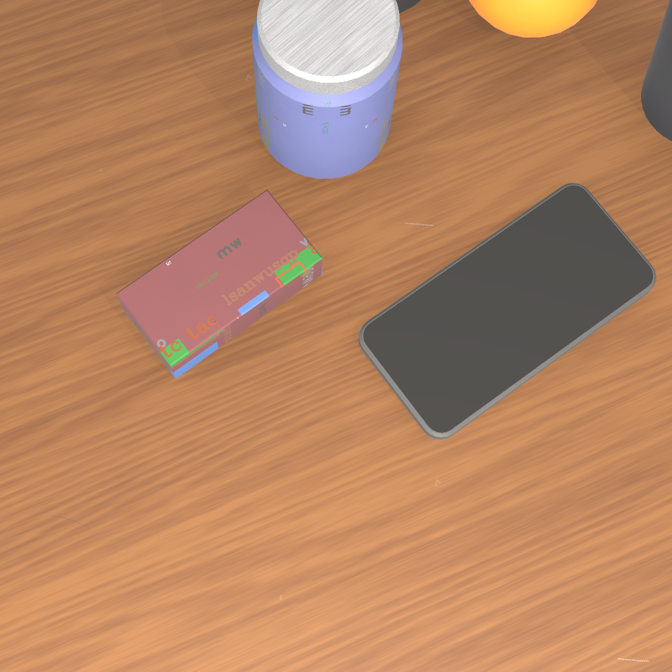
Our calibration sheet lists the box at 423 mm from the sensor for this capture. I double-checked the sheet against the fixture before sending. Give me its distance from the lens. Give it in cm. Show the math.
Distance = 42.3 cm (from the question)
There's nothing to calculate: the depth is 42.3 cm.
